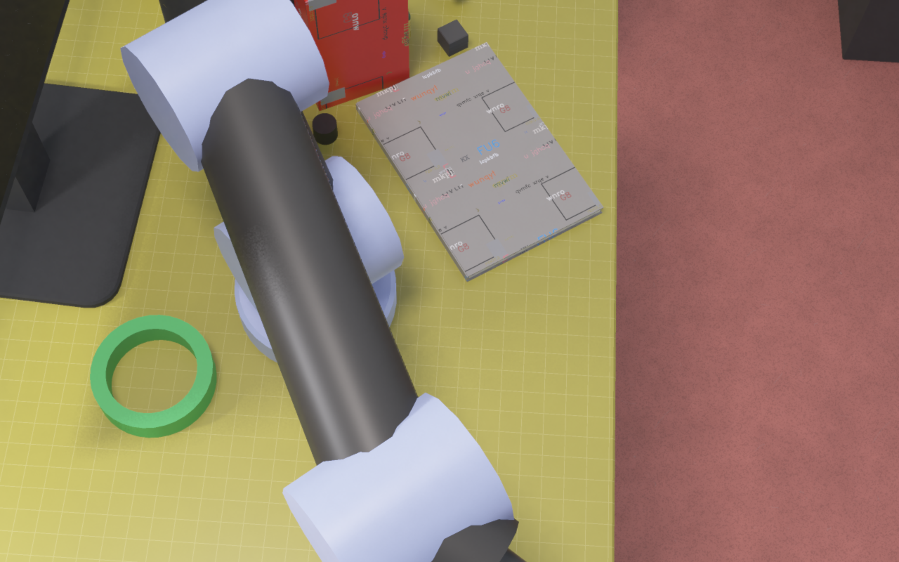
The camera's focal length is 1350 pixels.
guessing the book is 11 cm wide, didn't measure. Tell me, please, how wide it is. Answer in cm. 14.4 cm
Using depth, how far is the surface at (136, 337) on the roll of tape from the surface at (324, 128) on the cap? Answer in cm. 25.7 cm
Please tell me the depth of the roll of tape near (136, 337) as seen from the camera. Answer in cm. 114.9 cm
